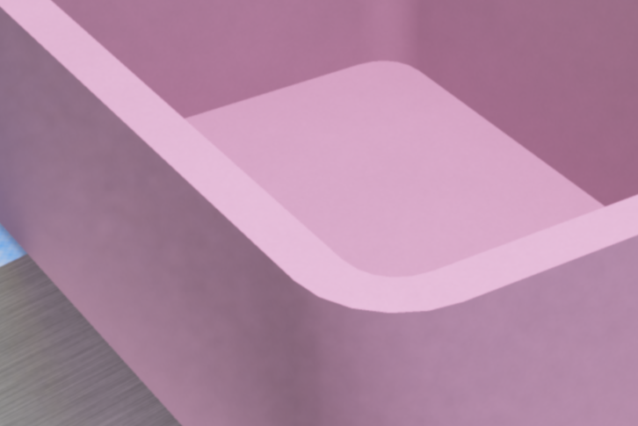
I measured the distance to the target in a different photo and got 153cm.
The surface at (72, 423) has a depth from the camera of 32cm.
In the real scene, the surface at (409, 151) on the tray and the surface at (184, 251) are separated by 9cm, point to point.
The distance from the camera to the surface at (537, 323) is 27cm.
